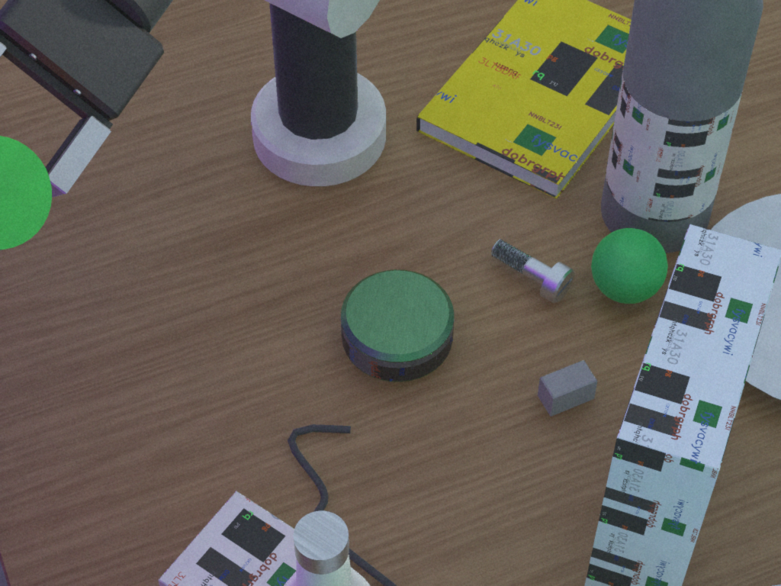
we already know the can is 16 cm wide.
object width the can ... 16 cm
